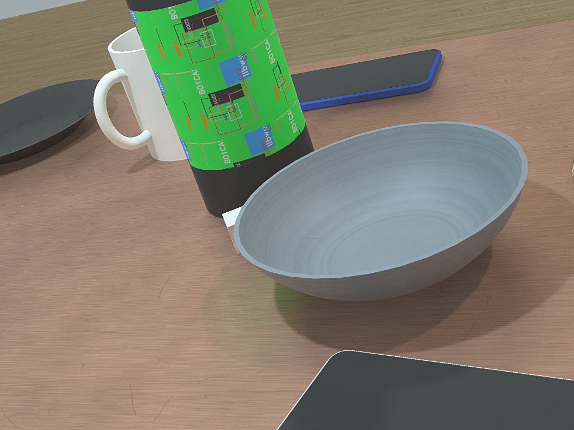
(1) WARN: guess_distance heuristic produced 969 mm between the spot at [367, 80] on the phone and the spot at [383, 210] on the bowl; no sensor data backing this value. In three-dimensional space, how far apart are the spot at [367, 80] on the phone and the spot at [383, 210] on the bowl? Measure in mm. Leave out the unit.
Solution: 226
